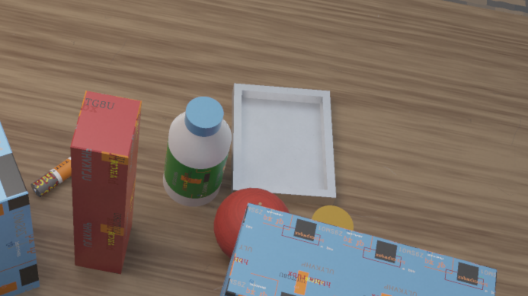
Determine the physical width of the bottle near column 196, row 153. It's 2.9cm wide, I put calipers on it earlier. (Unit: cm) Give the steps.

Physical size ≈ 2.9 cm, as given
There's nothing to calculate: the width is 2.9 cm.
